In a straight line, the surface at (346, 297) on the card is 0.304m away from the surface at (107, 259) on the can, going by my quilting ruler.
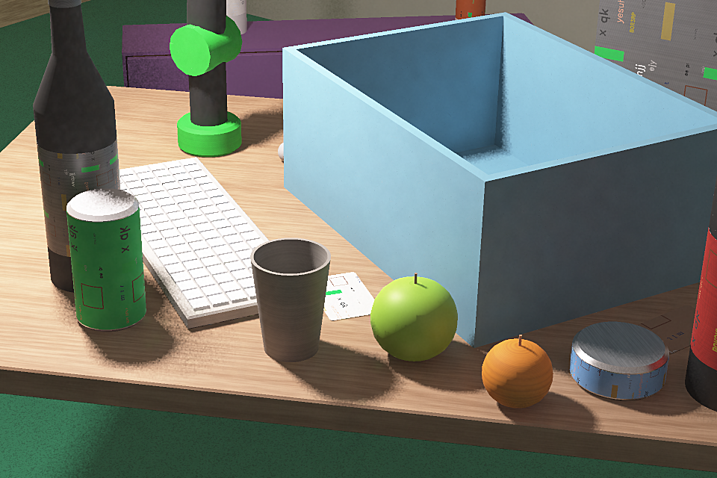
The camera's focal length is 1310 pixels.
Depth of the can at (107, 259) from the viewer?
1.483m
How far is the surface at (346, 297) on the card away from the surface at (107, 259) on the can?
0.304m
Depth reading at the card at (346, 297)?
1.611m
